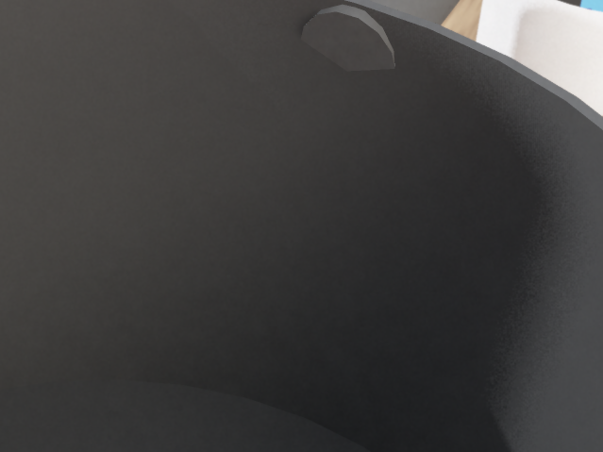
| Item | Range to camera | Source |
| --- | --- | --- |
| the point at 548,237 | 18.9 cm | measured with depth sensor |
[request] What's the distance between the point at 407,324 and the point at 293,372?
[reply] 3.2 cm
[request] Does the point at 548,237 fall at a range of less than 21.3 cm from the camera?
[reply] yes
